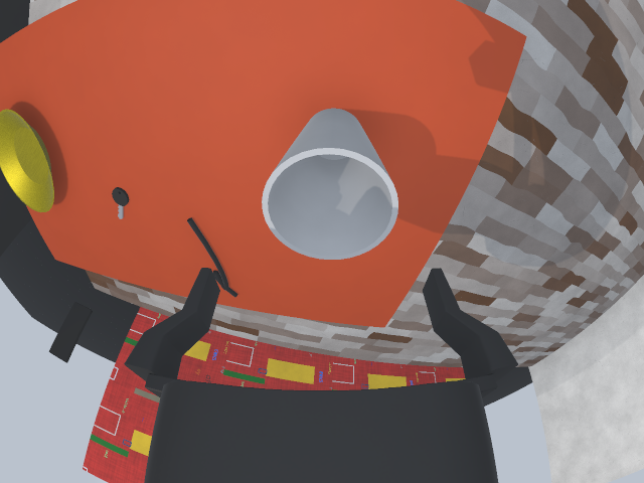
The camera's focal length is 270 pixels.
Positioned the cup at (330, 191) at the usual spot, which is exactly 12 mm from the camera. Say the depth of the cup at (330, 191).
That 12 mm doesn't fit this picture. I'd estimate 190 mm.
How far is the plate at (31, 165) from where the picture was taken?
about 214 mm
